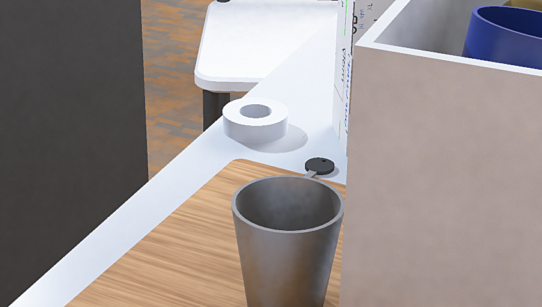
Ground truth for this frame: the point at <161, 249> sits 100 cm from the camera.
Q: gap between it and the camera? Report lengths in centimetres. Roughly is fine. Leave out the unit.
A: 100
